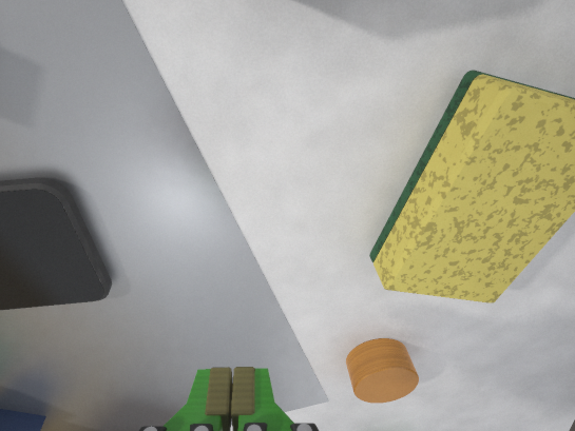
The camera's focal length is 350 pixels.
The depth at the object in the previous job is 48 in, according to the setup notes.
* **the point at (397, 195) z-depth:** 7 in
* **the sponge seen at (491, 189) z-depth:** 6 in
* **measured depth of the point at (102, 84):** 5 in
